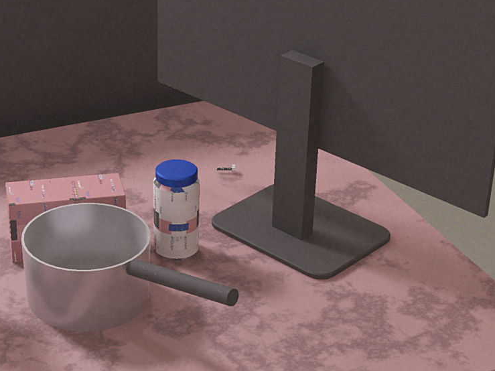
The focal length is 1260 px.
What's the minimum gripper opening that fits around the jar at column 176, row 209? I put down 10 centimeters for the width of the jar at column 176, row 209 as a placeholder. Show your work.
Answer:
Distance from the camera ≈ 173.8 cm
Edge pixels: (153, 209), (198, 209)
Apparent span = 198 - 153 = 45 px
Physical span = distance from the camera × apparent span / focal length = 173.8 × 45 / 1260 = 6.2 cm
